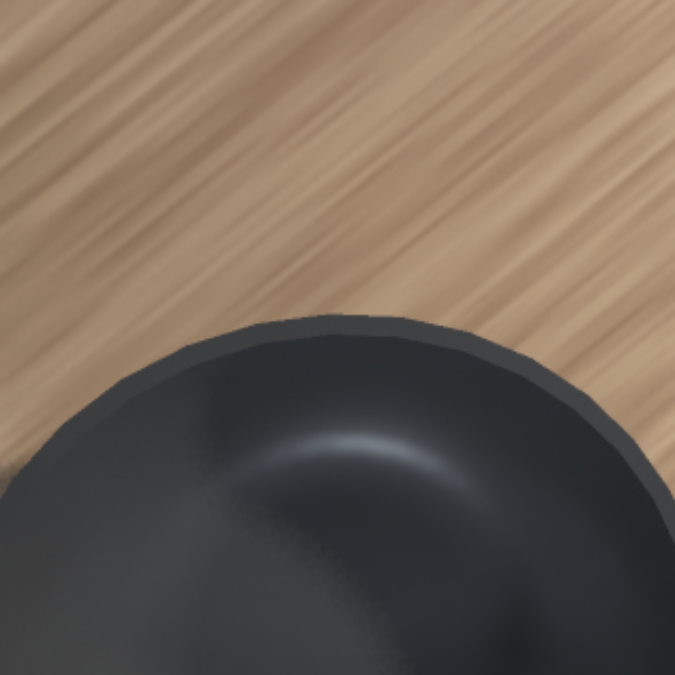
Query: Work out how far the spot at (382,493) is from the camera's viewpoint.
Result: Close to 19.1 centimetres.
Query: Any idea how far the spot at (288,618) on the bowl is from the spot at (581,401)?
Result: About 6.8 centimetres apart.
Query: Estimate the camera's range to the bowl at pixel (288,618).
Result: Close to 19.3 centimetres.
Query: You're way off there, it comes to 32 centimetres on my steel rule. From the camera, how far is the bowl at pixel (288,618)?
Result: I'll go with the given 32 centimetres.
